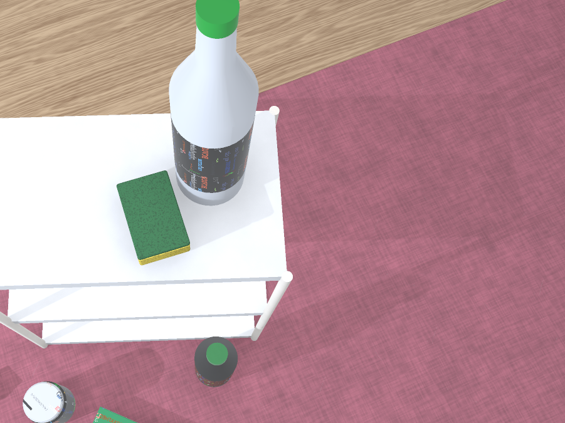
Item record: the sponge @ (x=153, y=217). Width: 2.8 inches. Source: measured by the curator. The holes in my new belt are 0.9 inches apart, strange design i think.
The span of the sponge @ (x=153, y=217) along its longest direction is 4.6 inches.
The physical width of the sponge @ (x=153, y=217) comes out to 2.8 inches.
